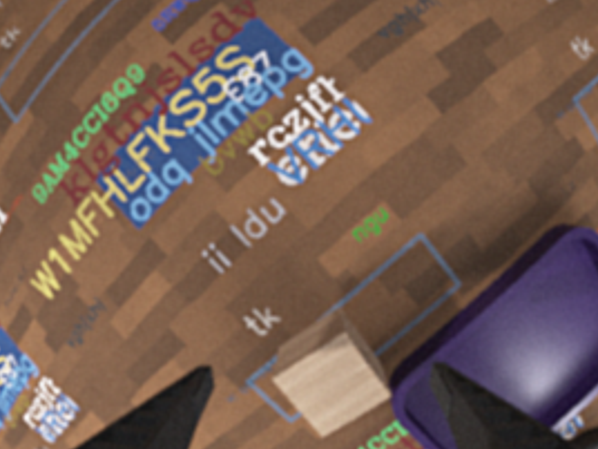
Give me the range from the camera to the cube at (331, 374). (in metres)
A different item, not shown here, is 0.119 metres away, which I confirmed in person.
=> Somewhere near 0.171 metres.
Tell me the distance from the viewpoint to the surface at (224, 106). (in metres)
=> 0.204 metres.
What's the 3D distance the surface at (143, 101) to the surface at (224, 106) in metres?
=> I get 0.048 metres.
